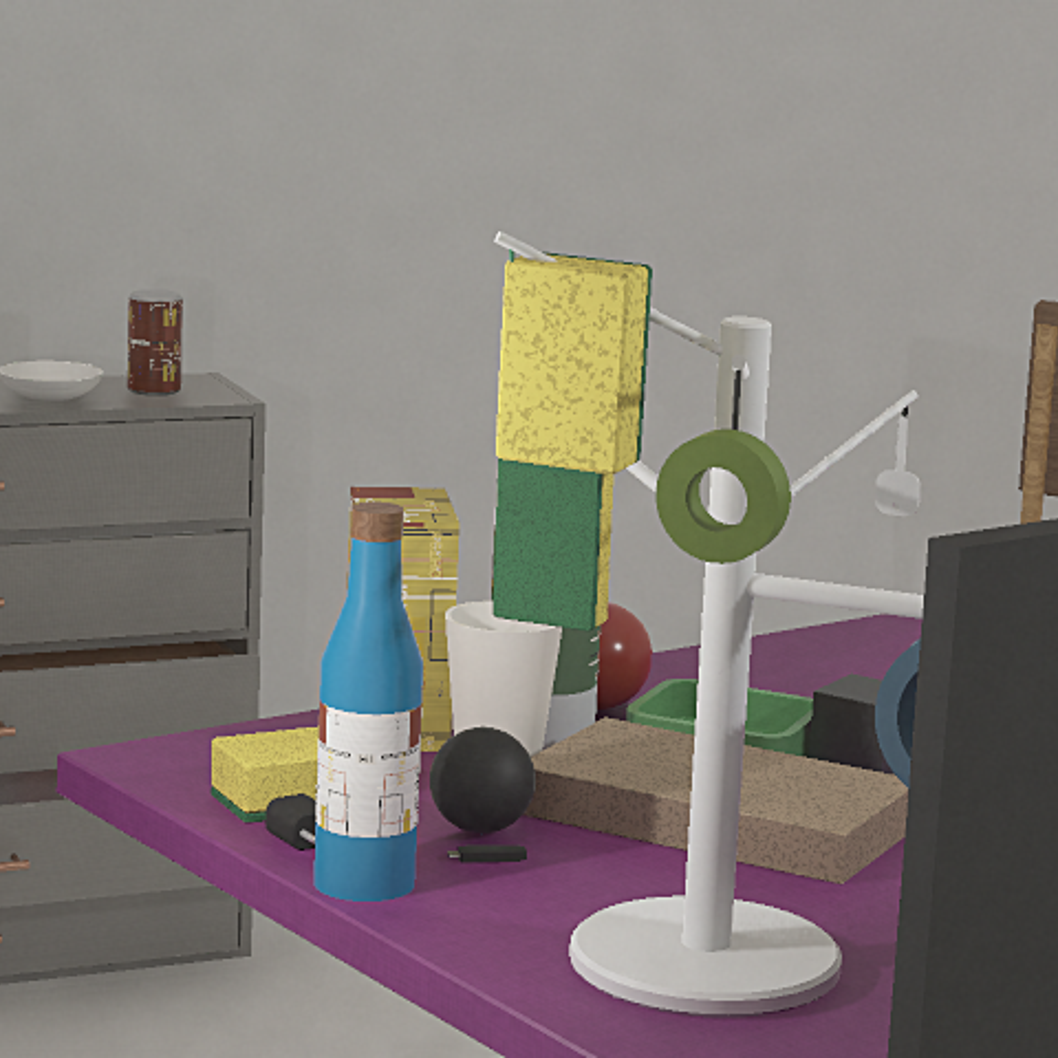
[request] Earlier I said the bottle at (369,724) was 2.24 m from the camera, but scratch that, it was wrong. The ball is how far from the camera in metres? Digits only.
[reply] 1.91
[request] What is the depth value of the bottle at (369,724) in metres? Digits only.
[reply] 1.79
